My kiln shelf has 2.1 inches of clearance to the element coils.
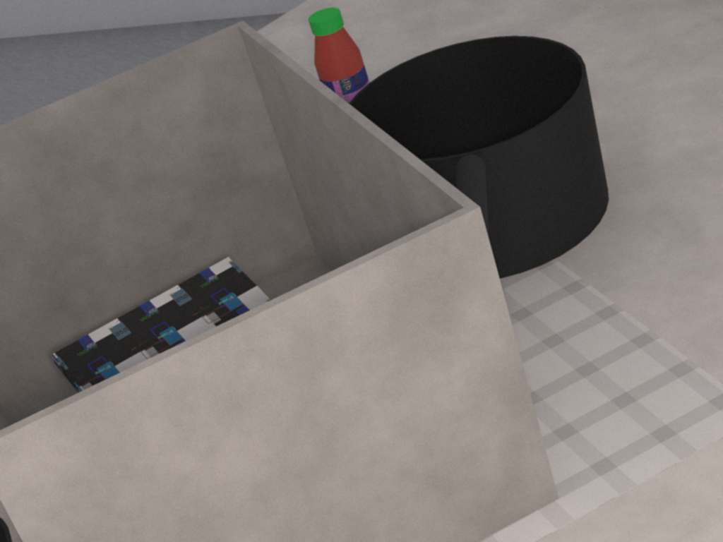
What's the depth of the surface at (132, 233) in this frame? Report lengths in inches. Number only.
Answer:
46.9
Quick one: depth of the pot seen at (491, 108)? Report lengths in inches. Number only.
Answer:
51.2
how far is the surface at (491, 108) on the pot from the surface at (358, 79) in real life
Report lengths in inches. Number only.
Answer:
5.4
